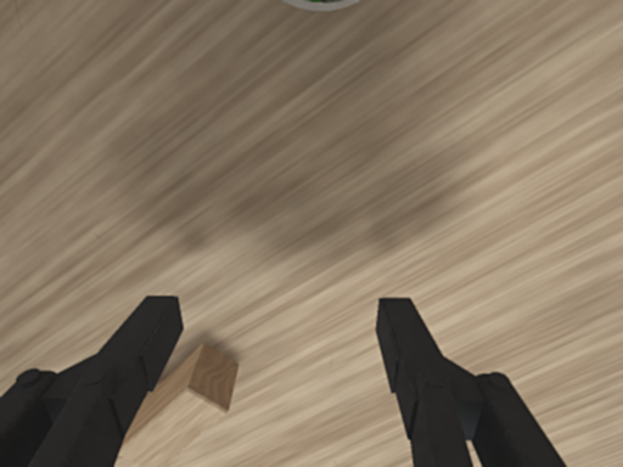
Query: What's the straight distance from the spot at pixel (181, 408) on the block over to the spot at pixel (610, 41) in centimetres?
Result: 21.2
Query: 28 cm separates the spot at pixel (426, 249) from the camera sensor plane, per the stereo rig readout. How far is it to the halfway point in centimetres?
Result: 14
